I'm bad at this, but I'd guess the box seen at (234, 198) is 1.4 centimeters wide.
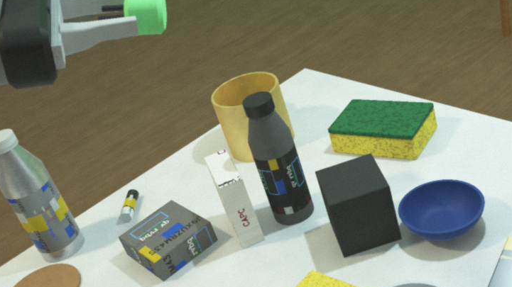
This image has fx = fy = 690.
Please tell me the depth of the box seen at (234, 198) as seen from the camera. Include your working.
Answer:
True size ≈ 2.6 cm
Endpoints: (222, 203), (247, 193)
Size in the image = √((247 − 222)² + (203 − 193)²) = 27 px
Depth = focal length × true size ÷ size in the image = 690 × 2.6 ÷ 27 = 66.4 cm
